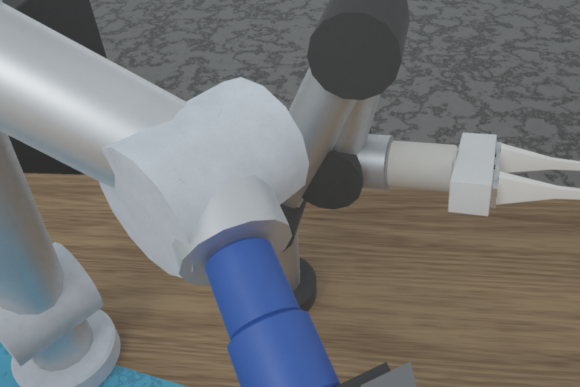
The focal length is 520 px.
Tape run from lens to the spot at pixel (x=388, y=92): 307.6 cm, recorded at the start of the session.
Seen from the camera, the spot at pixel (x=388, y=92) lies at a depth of 307.6 cm.
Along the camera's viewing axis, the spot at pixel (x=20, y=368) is 68.9 cm out.
